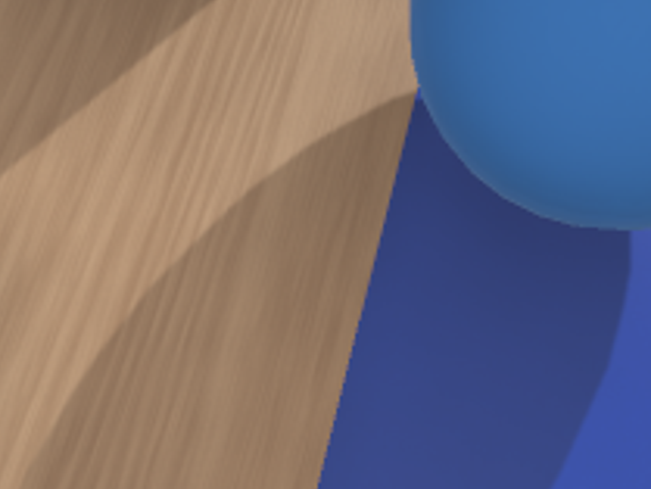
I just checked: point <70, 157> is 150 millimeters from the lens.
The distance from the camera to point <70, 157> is 150 millimeters.
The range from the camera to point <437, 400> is 143 millimeters.
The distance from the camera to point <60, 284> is 142 millimeters.
